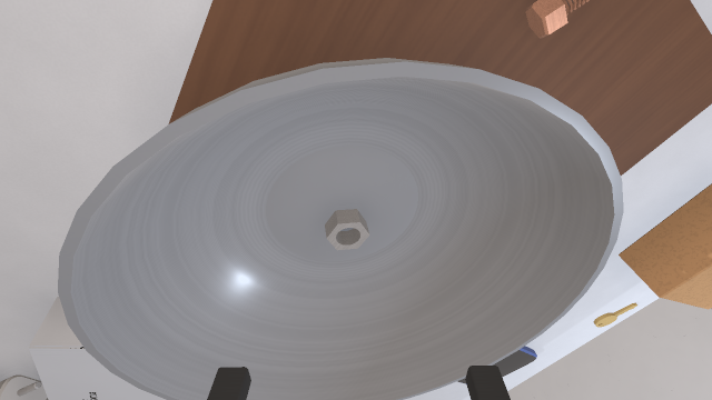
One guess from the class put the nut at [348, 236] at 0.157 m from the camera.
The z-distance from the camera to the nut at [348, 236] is 0.183 m.
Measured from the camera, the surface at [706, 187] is 0.222 m away.
